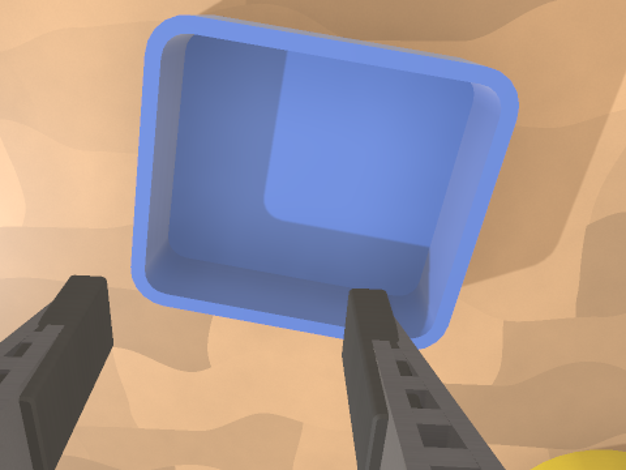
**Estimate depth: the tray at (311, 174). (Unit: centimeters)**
~25.5 cm

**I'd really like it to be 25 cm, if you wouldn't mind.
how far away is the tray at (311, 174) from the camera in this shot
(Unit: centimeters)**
~25.5 cm

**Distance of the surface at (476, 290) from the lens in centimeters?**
~27.9 cm

